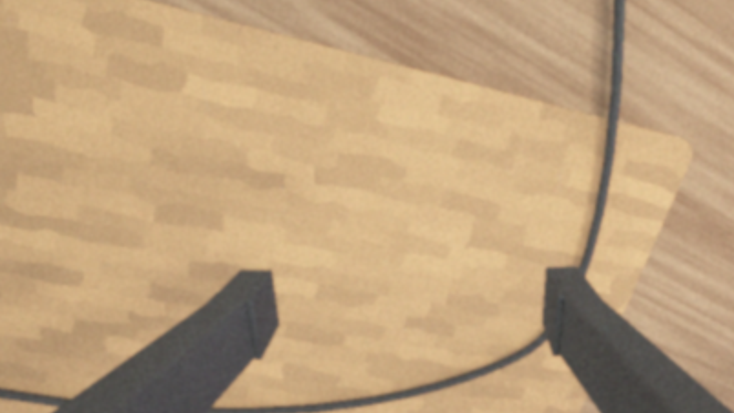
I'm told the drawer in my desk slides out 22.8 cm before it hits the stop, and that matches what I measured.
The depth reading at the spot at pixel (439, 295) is 25.3 cm.
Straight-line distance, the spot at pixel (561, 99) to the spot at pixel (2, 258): 28 cm.
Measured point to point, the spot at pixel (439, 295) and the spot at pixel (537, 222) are 6.5 cm apart.
